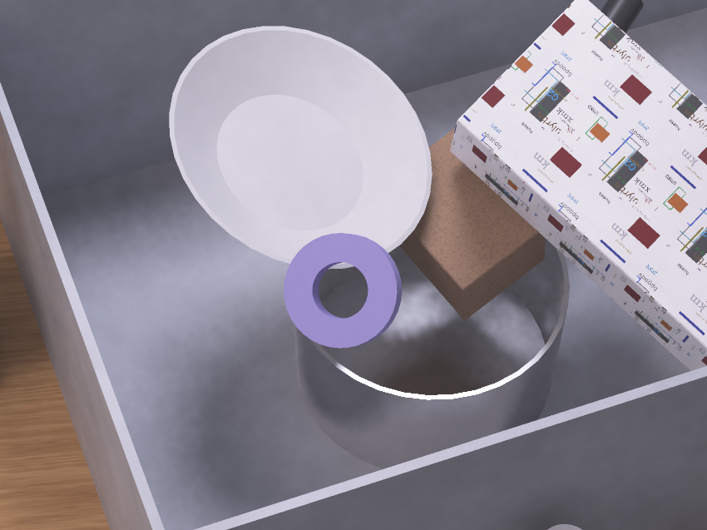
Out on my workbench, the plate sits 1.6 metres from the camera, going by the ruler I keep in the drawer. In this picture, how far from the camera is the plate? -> 1.6 metres
